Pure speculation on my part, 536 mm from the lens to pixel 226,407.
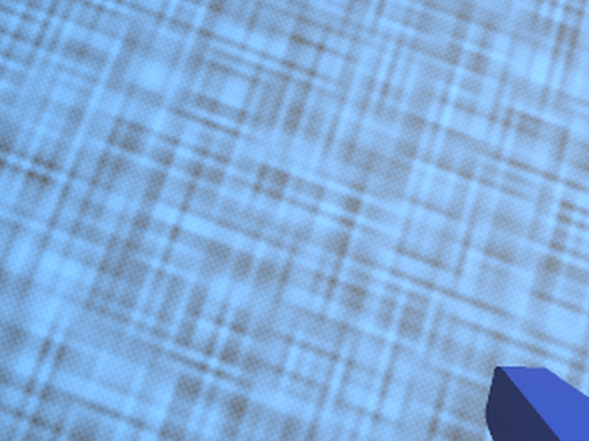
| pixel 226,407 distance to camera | 113 mm |
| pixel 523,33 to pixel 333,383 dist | 57 mm |
